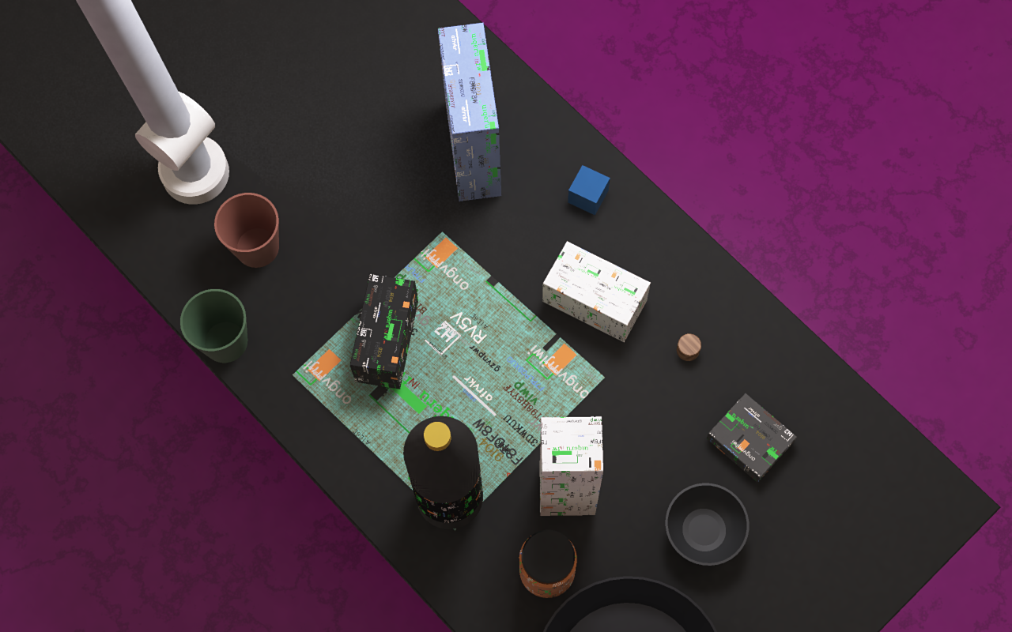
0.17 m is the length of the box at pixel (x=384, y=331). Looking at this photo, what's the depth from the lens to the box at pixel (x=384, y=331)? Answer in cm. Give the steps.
Physical size ≈ 17.0 cm (your figure)
Edge pixels: (373, 384), (395, 278)
Apparent size = √((395 − 373)² + (384 − 278)²) = 108 px
Focal length ≈ 1590 px
Depth = focal length × physical size / apparent size = 1590 × 17.0 / 108 = 250.3 cm
